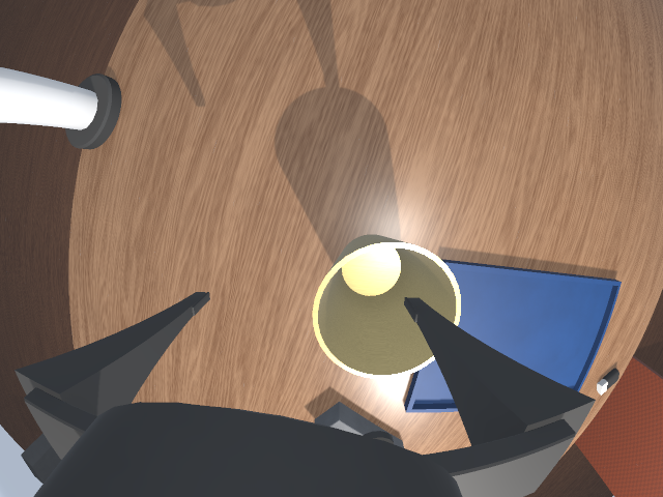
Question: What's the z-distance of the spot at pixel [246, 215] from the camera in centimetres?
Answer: 25.5 cm

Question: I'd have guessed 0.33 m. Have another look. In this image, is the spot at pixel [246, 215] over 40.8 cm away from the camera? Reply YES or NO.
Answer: NO

